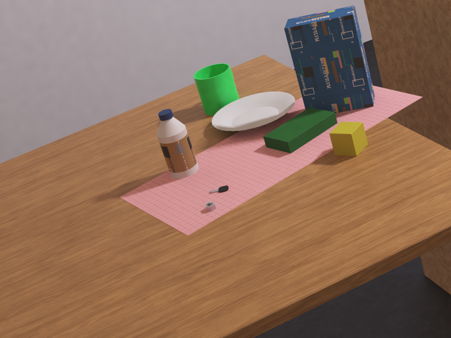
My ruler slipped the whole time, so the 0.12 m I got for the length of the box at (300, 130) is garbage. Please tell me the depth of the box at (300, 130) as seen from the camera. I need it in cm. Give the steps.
Physical size ≈ 15.5 cm
Opposite edges: (271, 148), (330, 111)
Apparent size = √((330 − 271)² + (148 − 111)²) = 70 px
Focal length ≈ 920 px
Depth = focal length × physical size / apparent size = 920 × 15.5 / 70 = 203.7 cm
